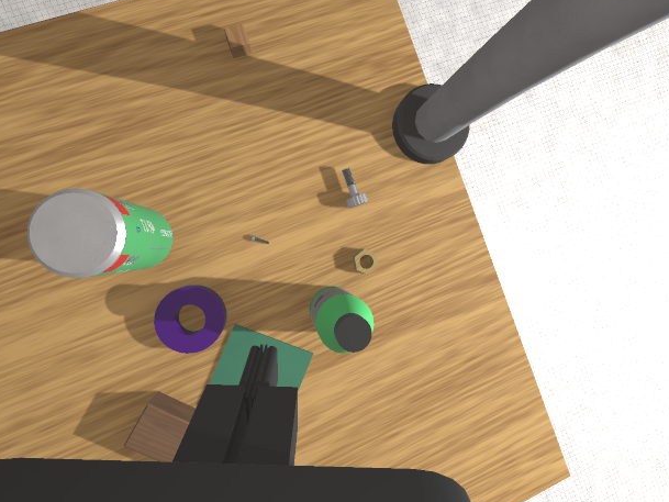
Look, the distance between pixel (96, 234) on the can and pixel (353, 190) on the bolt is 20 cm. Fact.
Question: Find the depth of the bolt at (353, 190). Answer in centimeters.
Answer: Around 31.3 cm

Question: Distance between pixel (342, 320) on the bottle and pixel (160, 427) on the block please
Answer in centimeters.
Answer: Around 18.1 cm

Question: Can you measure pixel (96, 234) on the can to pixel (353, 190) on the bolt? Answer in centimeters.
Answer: 20 cm

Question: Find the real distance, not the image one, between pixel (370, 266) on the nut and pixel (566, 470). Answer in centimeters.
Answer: Around 30.6 cm

